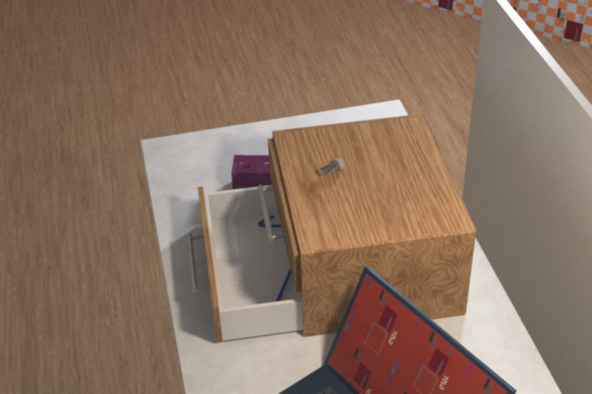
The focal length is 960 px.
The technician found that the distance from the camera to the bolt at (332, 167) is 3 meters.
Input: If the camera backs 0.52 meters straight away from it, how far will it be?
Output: It works out to 3.52 meters.
